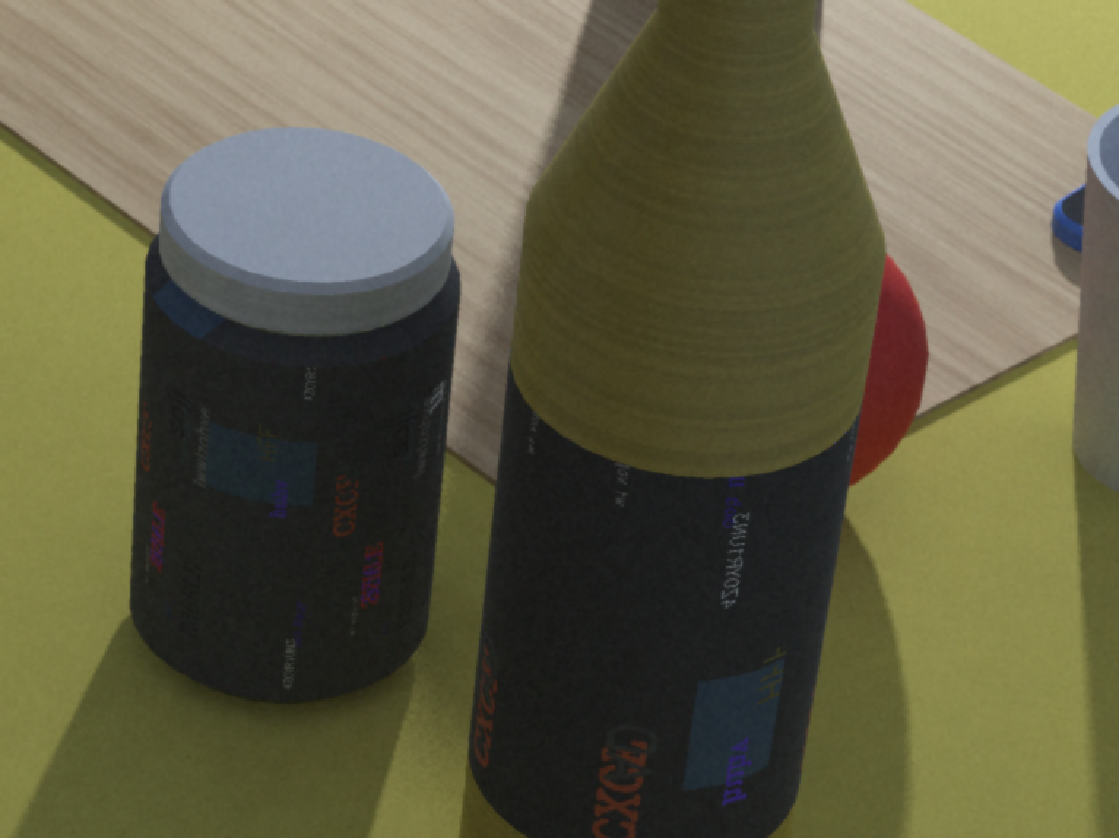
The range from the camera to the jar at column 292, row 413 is 1.06 meters.
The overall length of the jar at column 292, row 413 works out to 0.14 meters.
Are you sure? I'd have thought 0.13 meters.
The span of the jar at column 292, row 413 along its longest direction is 0.14 meters.
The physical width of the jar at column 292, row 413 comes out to 0.07 meters.
